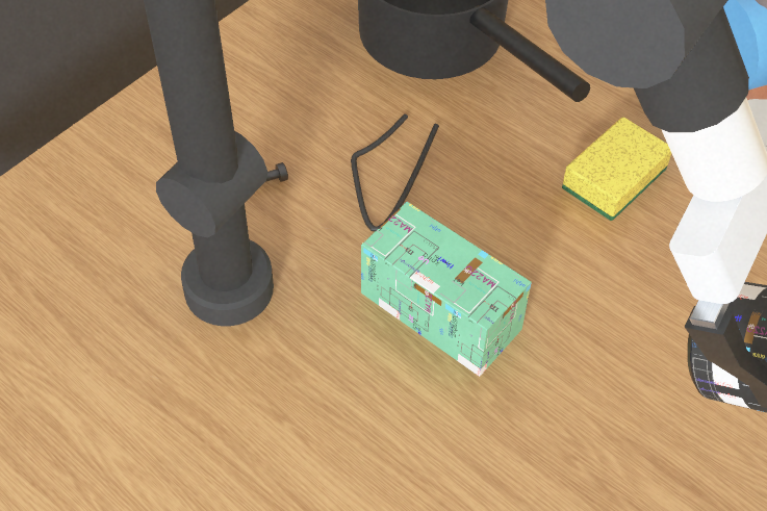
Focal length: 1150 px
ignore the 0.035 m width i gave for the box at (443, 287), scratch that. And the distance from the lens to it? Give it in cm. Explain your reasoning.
True span ≈ 9.6 cm
Opposite edges: (412, 328), (472, 244)
Apparent span = √((472 − 412)² + (328 − 244)²) = 103 px
Depth = focal length × true span / apparent span = 1150 × 9.6 / 103 = 107.2 cm
